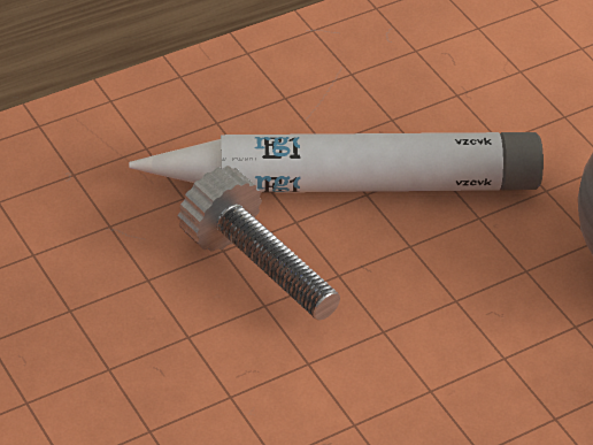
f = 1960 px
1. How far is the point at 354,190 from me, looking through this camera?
Approx. 588mm.
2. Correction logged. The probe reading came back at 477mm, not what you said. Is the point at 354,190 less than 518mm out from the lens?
Yes.
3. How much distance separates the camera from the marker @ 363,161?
Approx. 472mm.
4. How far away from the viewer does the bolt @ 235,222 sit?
Approx. 456mm.
